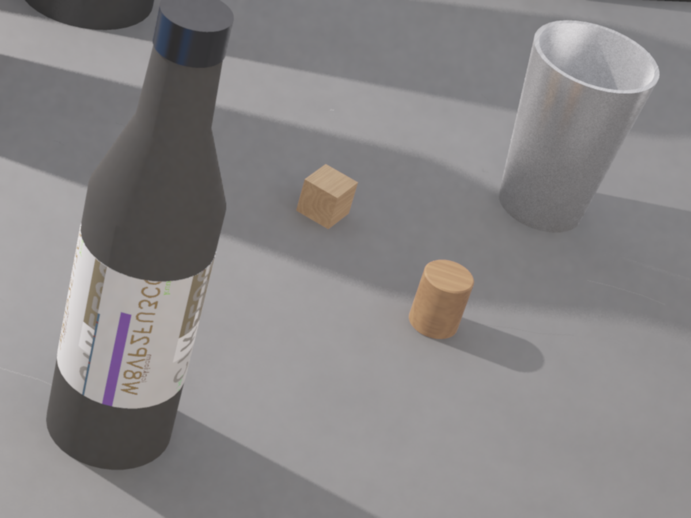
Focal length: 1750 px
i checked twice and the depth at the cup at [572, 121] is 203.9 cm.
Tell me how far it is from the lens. 203.9 cm
